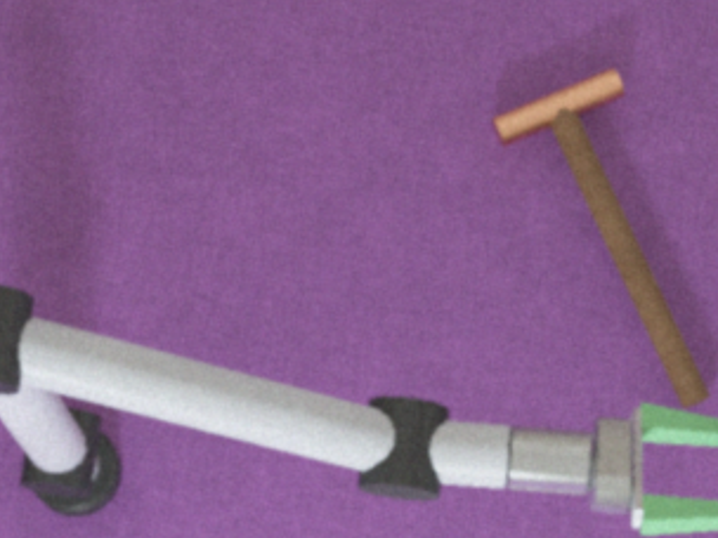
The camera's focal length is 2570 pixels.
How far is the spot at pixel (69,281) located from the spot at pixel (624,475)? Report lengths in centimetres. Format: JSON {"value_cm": 61}
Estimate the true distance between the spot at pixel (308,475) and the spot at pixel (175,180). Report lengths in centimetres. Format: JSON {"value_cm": 28}
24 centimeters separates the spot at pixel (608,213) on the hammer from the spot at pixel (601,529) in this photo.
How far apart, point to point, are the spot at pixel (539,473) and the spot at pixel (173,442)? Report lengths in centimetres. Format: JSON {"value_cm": 43}
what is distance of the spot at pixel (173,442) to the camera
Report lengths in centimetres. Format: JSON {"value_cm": 194}
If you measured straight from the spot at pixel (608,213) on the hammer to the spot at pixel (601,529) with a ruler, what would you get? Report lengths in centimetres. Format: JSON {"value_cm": 24}
